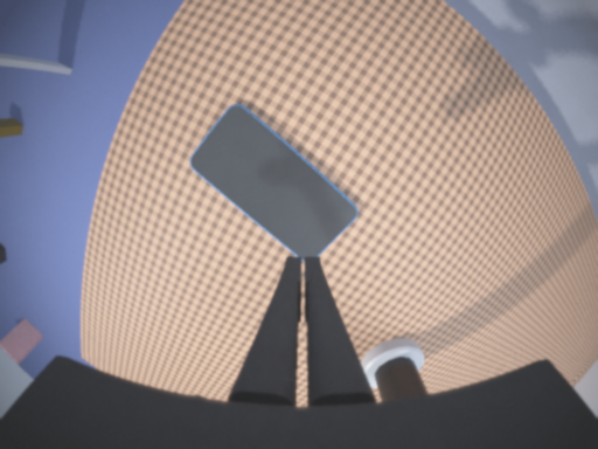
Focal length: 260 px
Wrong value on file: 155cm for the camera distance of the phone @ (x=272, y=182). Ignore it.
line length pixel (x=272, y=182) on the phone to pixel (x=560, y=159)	39cm
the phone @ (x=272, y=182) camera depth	23cm
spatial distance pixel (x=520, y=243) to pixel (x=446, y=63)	25cm
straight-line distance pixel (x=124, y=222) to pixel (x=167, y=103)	14cm
